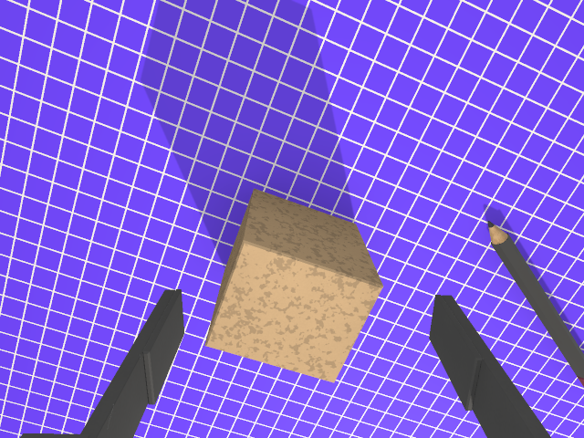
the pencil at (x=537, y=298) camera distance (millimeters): 249
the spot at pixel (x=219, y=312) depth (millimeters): 177
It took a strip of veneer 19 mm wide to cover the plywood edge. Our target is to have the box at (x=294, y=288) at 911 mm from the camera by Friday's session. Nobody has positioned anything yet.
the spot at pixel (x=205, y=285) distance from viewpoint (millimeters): 252
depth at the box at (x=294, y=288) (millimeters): 174
